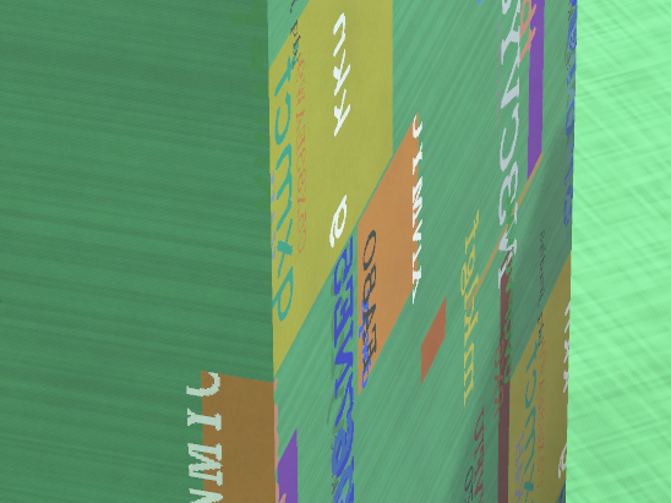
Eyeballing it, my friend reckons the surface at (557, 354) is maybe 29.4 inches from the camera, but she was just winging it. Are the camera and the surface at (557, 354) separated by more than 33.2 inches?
Yes.
